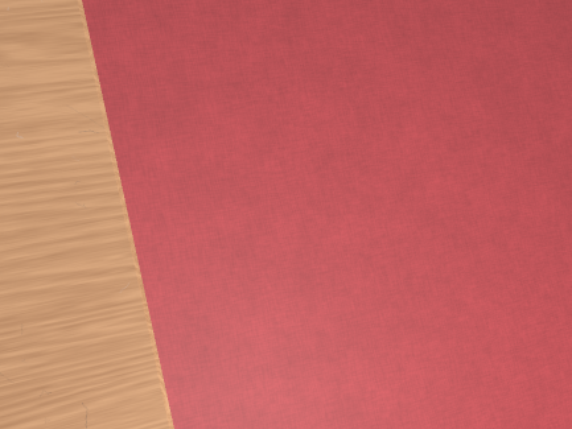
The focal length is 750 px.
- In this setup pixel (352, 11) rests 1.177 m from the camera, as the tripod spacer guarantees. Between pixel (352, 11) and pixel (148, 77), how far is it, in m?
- about 0.343 m
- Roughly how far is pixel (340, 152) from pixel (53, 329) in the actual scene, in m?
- about 0.907 m
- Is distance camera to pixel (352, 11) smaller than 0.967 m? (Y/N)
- N
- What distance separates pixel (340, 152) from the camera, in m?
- about 1.119 m
